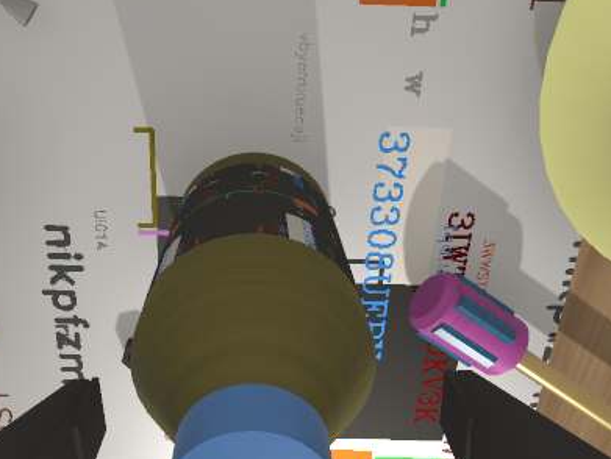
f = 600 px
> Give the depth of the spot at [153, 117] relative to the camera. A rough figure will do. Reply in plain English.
The spot at [153, 117] has a depth from the camera of 21 cm.
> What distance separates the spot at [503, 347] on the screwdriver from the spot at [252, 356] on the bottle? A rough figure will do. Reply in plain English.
As the crow flies, the spot at [503, 347] on the screwdriver to the spot at [252, 356] on the bottle is 14 cm.
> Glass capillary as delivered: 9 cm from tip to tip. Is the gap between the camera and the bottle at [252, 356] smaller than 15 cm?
Yes.
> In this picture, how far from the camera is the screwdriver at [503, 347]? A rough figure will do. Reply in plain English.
Seen from the camera, the screwdriver at [503, 347] lies at a depth of 22 cm.
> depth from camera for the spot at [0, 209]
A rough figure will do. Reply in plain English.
Along the camera's viewing axis, the spot at [0, 209] is 22 cm out.
